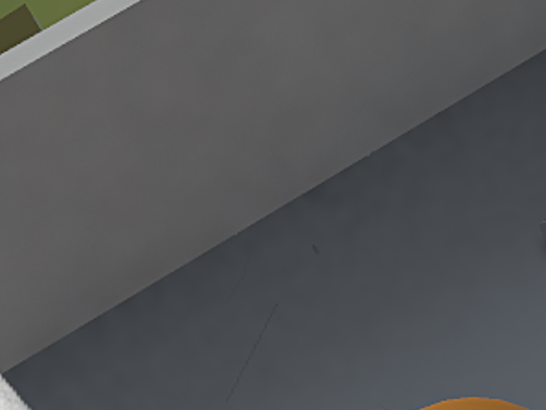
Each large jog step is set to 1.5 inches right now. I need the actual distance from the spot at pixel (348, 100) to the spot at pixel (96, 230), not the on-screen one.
3.5 inches

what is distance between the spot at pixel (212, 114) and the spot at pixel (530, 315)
4.4 inches

